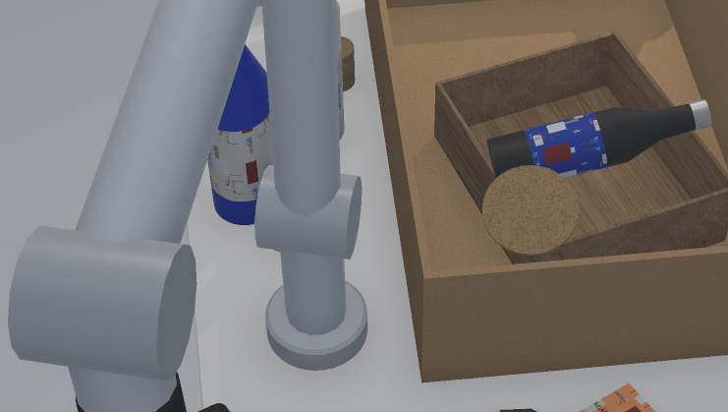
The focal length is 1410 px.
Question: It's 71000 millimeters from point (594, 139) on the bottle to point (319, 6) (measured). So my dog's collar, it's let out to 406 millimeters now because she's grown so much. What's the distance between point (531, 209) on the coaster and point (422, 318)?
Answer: 169 millimeters

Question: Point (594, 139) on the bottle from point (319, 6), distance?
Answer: 71000 millimeters can't be right. It looks like about 422 millimeters.

